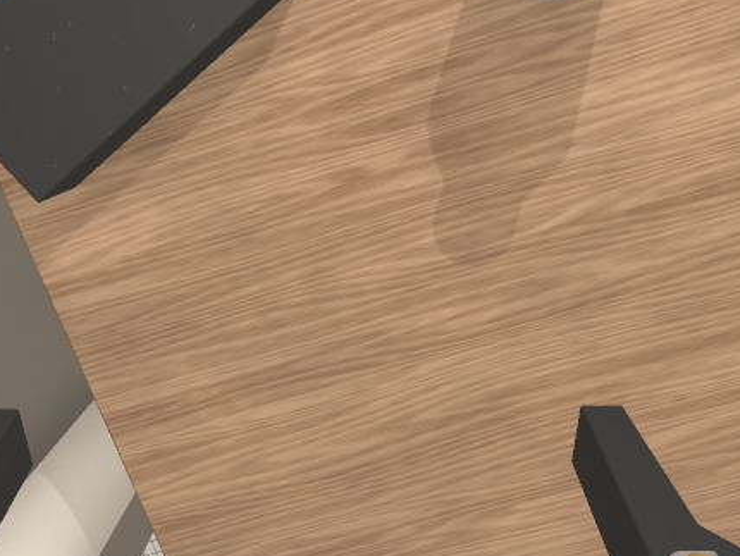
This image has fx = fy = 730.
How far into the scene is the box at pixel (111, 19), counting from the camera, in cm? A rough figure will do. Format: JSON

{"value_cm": 29}

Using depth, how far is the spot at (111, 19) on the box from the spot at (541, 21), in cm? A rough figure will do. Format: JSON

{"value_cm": 19}

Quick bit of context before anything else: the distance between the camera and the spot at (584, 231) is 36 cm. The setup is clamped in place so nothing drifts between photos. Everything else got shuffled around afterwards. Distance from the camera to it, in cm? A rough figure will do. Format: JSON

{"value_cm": 36}

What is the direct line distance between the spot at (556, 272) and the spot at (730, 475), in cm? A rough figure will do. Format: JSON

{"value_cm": 15}

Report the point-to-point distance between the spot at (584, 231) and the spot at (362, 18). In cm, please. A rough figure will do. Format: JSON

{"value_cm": 15}

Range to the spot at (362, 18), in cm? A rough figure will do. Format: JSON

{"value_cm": 33}

